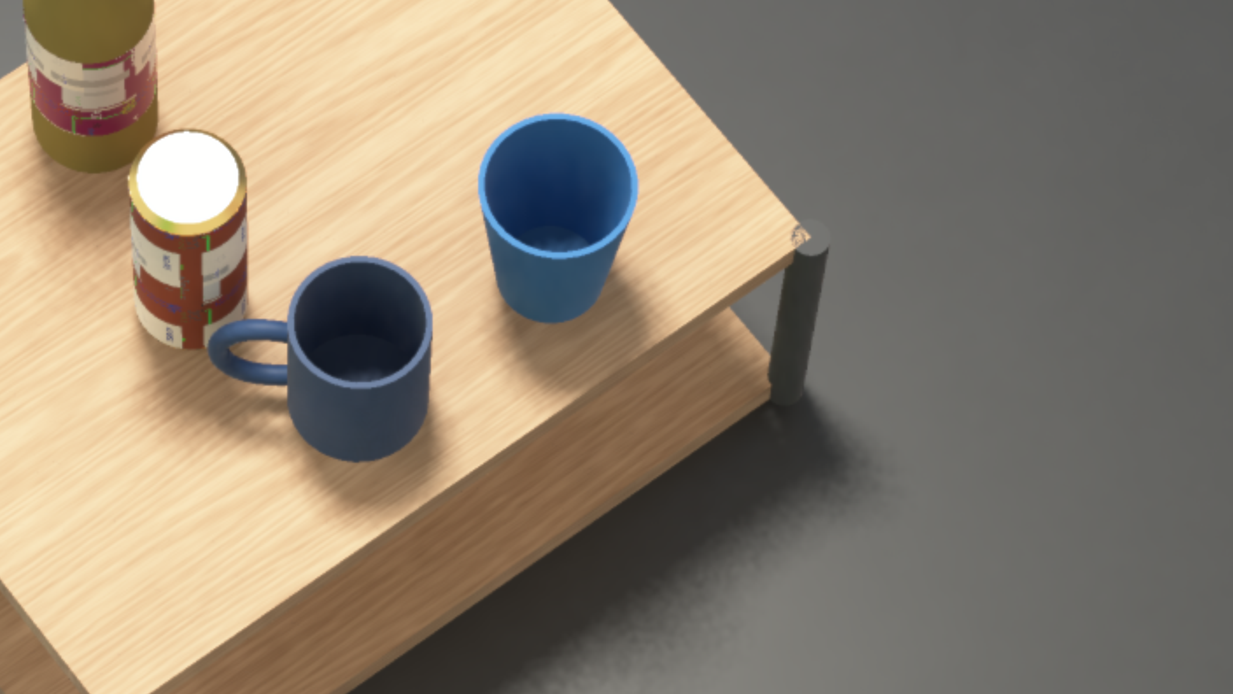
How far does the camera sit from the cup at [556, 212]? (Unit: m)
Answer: The depth is 3.03 m.
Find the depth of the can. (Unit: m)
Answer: 2.9 m or so.
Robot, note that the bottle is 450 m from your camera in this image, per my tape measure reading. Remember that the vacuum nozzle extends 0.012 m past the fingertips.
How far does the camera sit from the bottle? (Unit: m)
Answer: About 2.92 m, going by the photo. Is 450 m a typo?
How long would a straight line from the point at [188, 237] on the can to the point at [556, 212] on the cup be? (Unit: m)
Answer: Estimated: 0.21 m.
